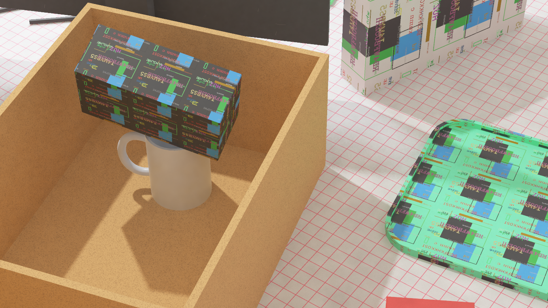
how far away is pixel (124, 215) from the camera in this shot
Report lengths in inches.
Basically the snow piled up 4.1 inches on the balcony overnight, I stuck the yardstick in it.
50 inches

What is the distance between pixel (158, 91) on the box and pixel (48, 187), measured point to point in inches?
9.3 inches

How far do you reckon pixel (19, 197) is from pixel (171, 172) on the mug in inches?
6.8 inches

